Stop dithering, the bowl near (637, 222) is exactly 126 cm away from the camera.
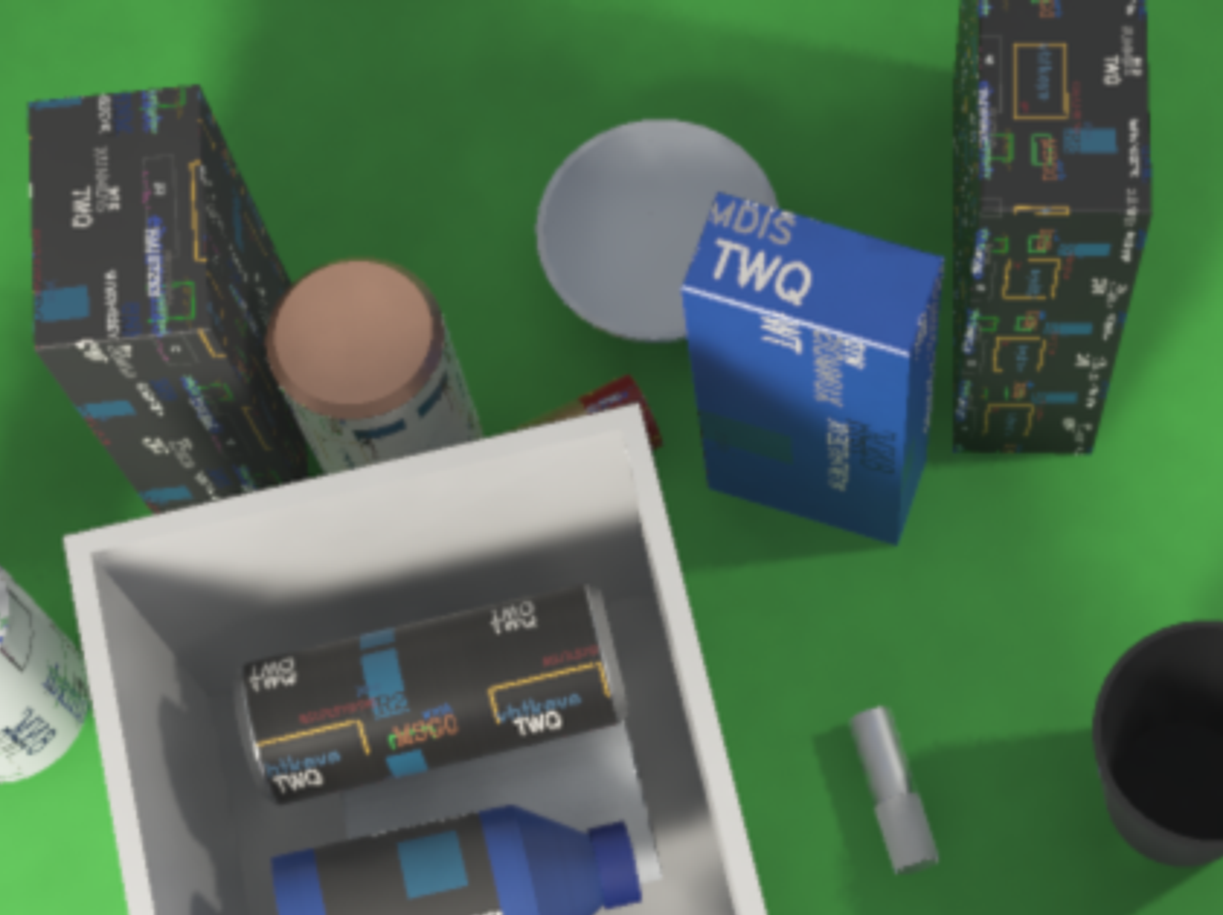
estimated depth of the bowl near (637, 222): 126 cm
